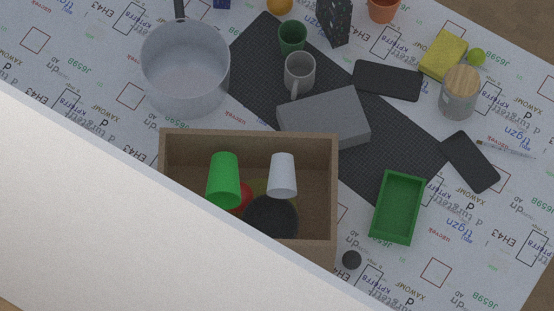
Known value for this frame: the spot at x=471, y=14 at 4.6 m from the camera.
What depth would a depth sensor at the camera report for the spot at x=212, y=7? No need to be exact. Approx. 3.8 m
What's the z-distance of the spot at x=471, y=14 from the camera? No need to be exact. 4.6 m
